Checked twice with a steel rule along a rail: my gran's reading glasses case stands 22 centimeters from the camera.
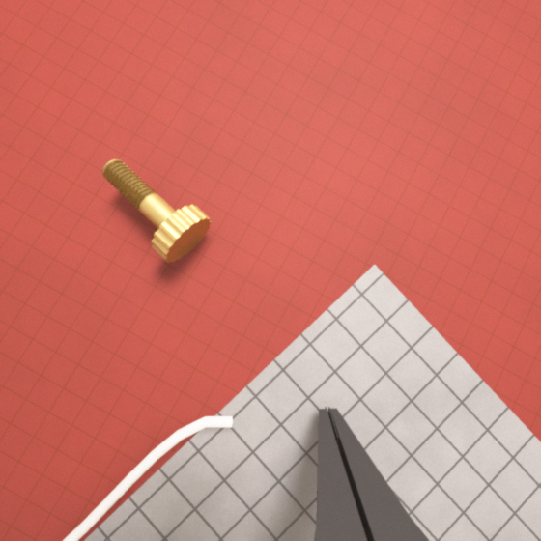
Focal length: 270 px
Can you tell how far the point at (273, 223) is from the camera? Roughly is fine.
The camera is 15 centimeters from the point at (273, 223).
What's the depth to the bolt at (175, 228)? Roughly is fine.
It's roughly 12 centimeters from the lens.
